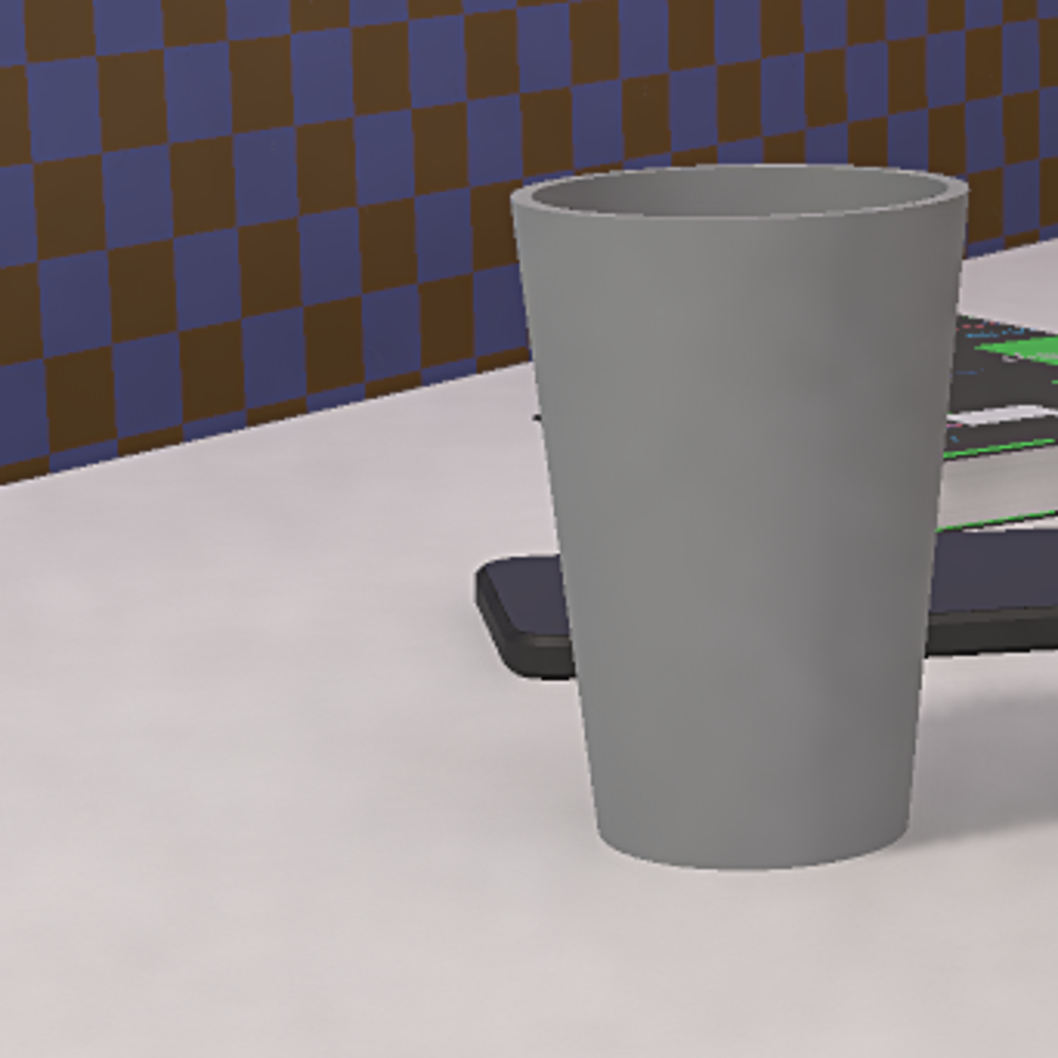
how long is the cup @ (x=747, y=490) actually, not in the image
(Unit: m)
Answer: approx. 0.111 m
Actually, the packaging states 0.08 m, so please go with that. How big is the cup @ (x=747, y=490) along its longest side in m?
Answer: 0.08 m
